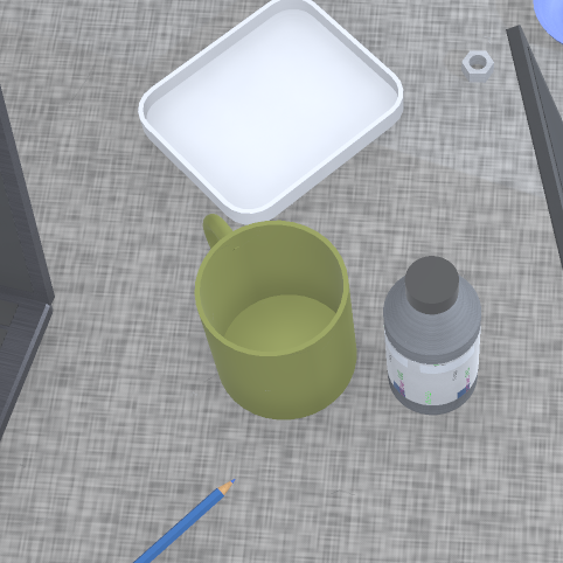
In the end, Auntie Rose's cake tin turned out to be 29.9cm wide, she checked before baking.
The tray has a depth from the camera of 99.6cm.
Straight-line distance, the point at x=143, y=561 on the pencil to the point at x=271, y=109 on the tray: 33cm.
